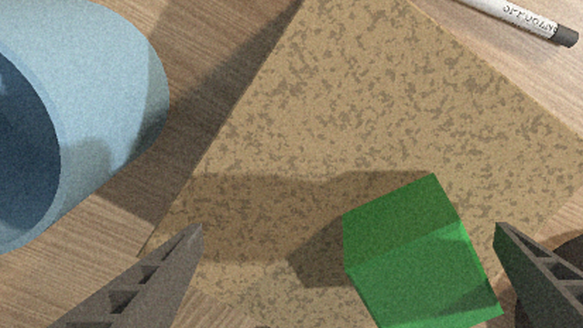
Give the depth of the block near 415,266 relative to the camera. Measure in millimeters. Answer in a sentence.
Measured from the camera, the block near 415,266 is 111 mm away.
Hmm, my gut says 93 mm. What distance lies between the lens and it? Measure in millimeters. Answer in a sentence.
Measured from the camera, the block near 415,266 is 111 mm away.
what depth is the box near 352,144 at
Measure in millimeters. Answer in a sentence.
Along the camera's viewing axis, the box near 352,144 is 136 mm out.
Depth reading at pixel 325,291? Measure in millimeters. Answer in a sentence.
The depth of pixel 325,291 is 159 mm.
